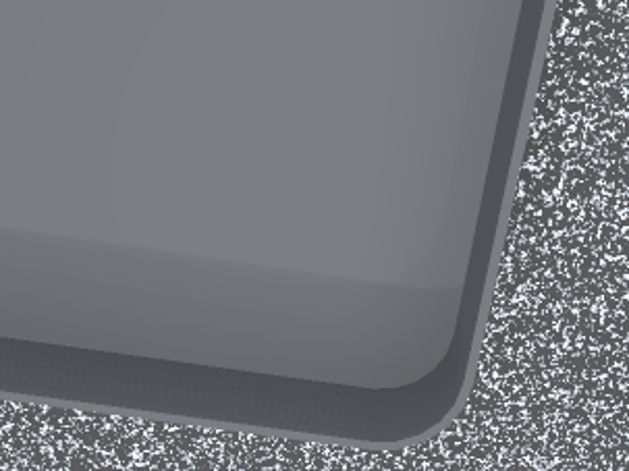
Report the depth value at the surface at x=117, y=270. 11.6 in
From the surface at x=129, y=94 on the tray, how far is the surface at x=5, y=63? 1.5 in
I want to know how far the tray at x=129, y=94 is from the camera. 10.9 in
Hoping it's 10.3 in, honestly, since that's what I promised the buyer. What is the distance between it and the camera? 10.9 in
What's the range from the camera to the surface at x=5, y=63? 10.9 in
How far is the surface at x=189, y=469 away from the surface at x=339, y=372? 2.8 in
